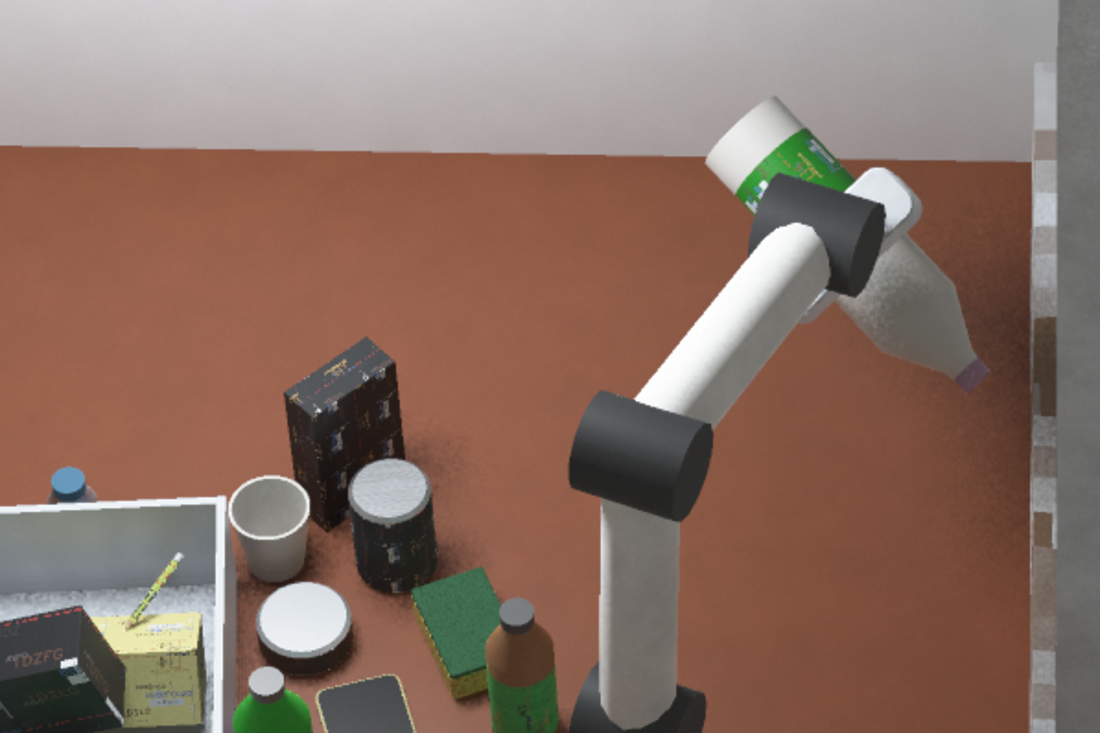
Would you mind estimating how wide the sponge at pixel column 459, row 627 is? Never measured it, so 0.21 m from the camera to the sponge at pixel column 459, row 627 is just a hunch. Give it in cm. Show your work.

Depth ≈ 496.0 cm
Edges: (428, 646), (498, 622)
Size in pixels = √((498 - 428)² + (646 - 622)²) = 74 px
Focal length ≈ 5580 px
True size = depth · size in pixels / focal length = 496.0 · 74 / 5580 = 6.6 cm
